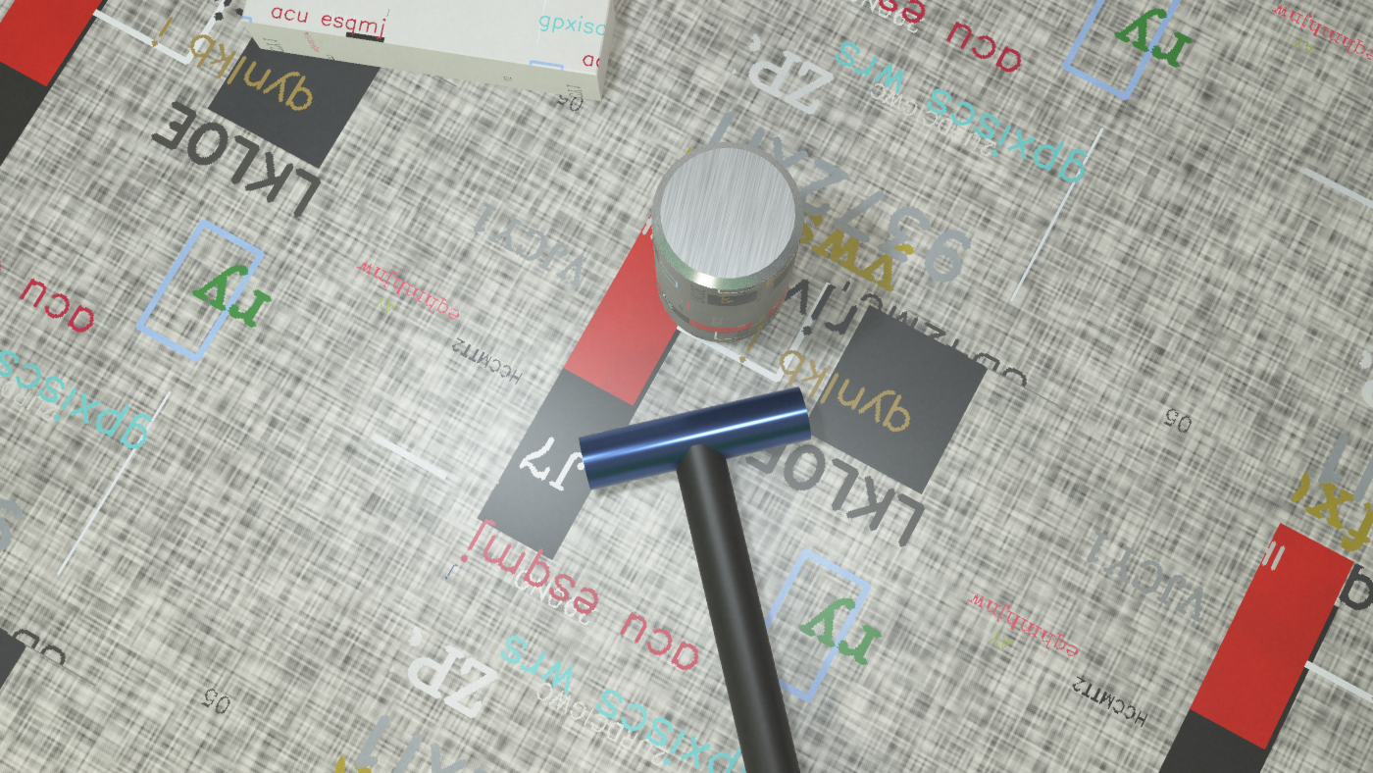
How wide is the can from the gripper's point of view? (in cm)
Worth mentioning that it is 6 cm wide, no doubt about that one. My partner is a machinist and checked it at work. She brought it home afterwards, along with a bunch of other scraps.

6 cm

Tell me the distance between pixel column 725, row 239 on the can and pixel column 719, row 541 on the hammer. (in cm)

14.8 cm

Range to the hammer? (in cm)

73.2 cm

